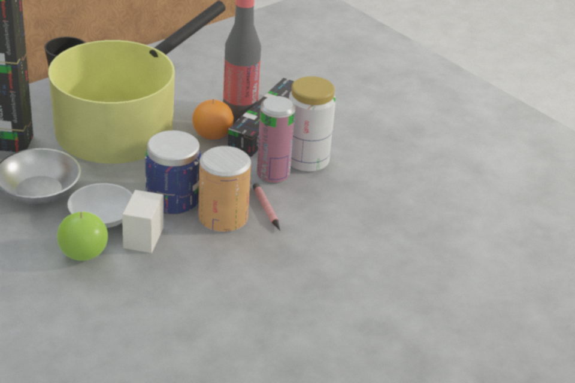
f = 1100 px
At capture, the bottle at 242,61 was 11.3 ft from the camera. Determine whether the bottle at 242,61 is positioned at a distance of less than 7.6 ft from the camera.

no

